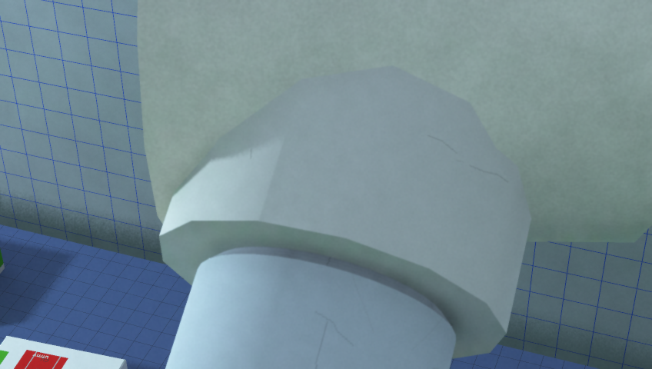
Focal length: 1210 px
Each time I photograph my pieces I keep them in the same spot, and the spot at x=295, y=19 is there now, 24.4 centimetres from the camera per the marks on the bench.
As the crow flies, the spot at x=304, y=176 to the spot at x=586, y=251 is 84.5 centimetres.
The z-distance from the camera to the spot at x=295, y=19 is 24.4 centimetres.
